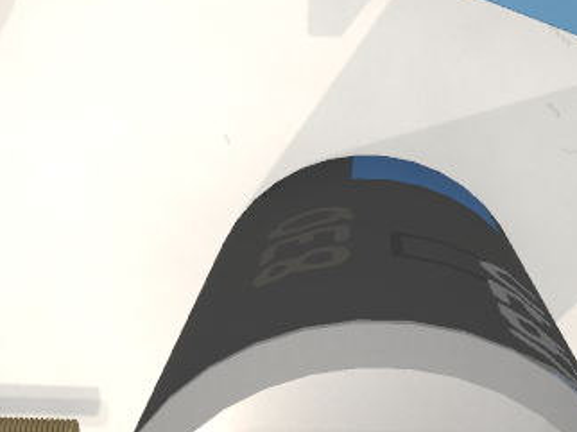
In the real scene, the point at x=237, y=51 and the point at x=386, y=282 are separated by 3.9 in, point to point.
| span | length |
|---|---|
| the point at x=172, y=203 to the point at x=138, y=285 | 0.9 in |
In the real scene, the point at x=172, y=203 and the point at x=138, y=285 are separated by 0.9 in, point to point.
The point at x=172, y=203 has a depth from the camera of 8.6 in.
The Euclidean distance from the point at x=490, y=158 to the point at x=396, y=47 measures 1.3 in.
